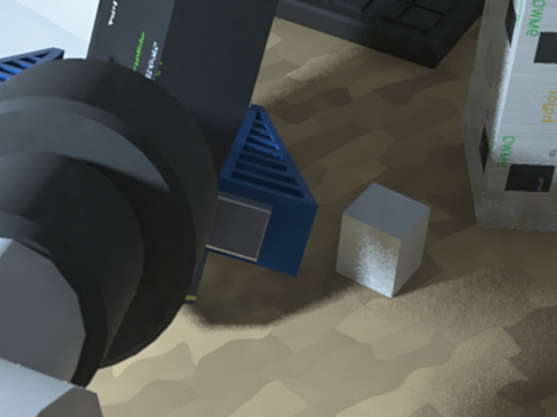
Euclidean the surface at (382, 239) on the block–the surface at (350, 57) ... 176 mm
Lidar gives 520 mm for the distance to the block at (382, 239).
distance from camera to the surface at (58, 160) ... 316 mm
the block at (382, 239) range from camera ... 520 mm
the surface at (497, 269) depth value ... 551 mm
